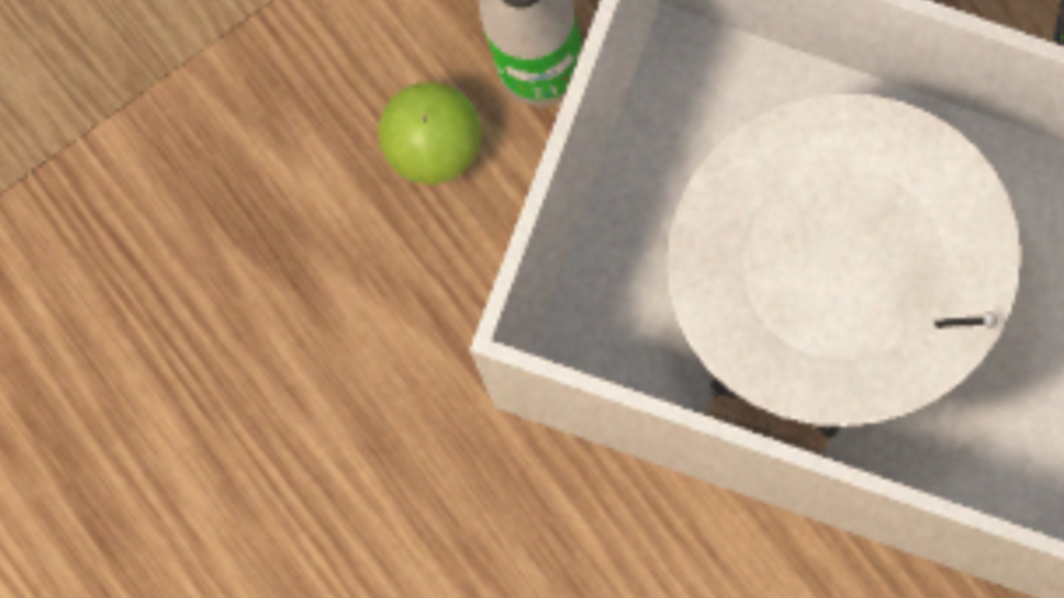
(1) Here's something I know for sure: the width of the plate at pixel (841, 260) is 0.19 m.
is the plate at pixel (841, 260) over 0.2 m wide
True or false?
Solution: False.
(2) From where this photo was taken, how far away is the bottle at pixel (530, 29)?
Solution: Relative to the camera, the bottle at pixel (530, 29) sits at a depth of 2.13 m.
